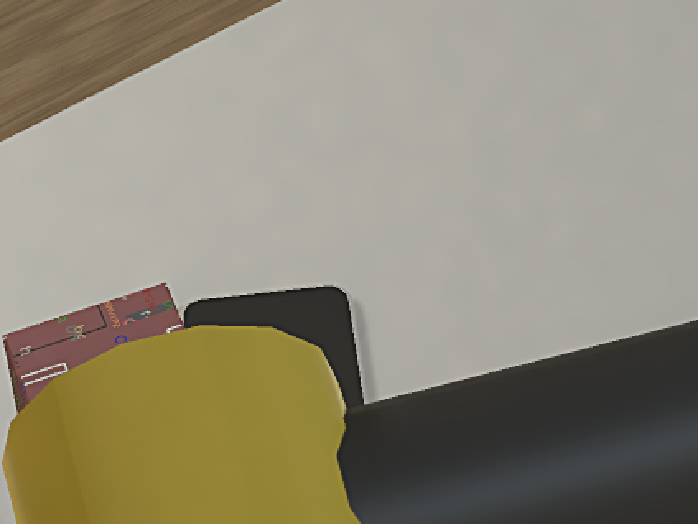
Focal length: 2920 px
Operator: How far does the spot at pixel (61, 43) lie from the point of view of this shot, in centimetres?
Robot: 170.3 cm
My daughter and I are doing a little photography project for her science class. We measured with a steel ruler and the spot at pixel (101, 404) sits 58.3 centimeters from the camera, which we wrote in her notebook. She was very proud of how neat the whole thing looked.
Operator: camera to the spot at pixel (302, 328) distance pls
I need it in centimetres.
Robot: 111.9 cm
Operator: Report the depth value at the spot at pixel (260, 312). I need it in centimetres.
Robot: 112.3 cm
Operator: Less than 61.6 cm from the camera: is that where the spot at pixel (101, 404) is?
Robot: yep
